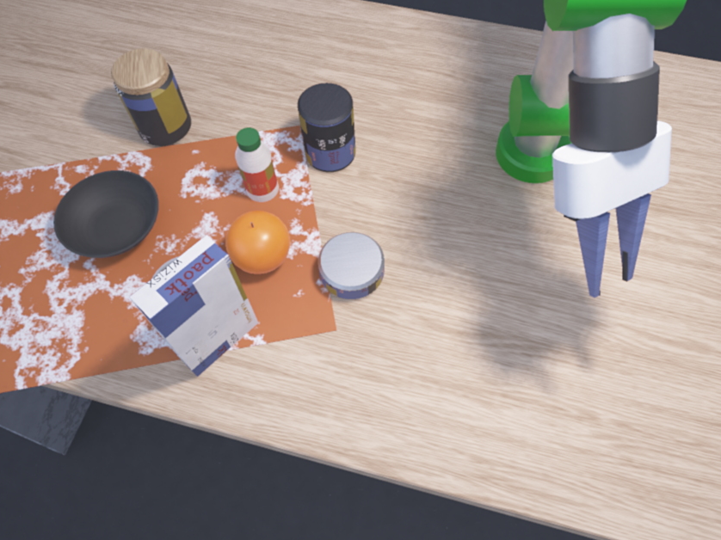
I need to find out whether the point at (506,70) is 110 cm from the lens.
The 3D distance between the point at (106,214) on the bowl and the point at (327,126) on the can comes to 33.4 cm.
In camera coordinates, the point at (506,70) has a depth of 98.4 cm.
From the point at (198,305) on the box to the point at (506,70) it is 62.7 cm.
